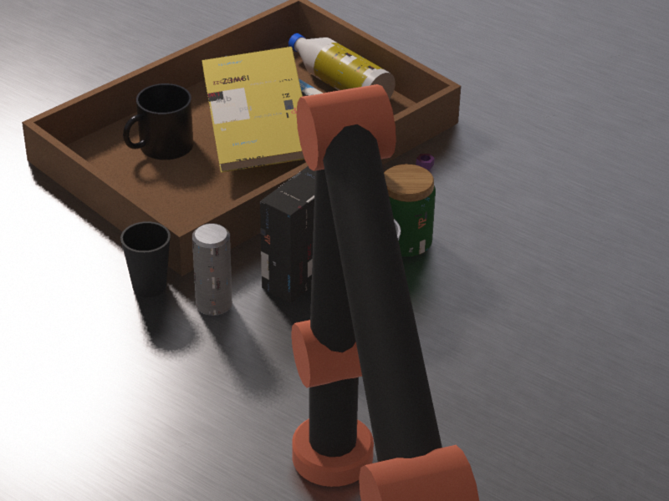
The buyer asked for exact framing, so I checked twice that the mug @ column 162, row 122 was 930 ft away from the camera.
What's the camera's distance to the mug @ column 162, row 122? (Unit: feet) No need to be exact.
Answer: I think there's been a mix-up: it looks like 8 ft, not 930 ft.
